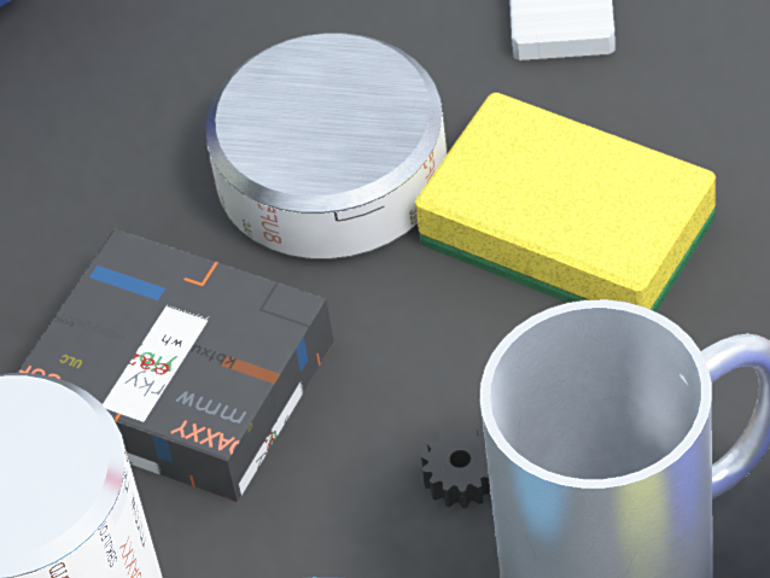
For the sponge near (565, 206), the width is 6.2cm.
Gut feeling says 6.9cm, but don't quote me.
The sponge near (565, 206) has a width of 6.2cm.
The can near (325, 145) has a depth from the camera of 102.5cm.
